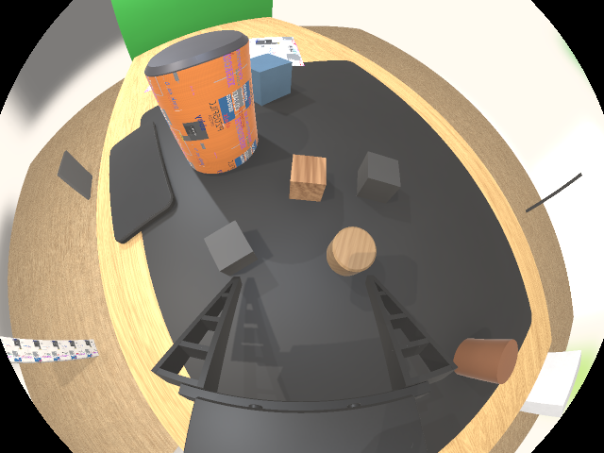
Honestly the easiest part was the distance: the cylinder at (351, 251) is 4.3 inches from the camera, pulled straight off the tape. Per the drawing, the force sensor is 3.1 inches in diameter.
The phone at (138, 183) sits 5 inches from the camera.
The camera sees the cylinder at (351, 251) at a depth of 4.3 inches.
